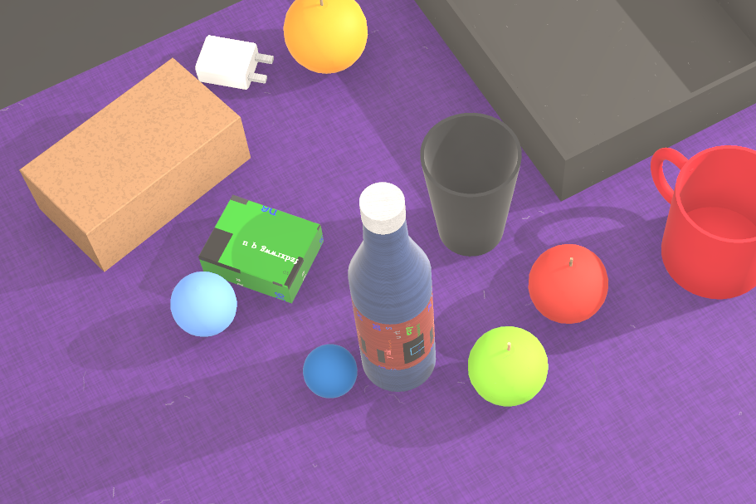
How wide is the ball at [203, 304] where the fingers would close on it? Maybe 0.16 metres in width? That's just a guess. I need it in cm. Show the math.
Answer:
Distance ≈ 107.5 cm
Edge pixels: (180, 327), (226, 281)
Size in pixels = √((226 - 180)² + (327 - 281)²) = 65 px
Focal length ≈ 1360 px
Physical size = distance × size in pixels / focal length = 107.5 × 65 / 1360 = 5.1 cm
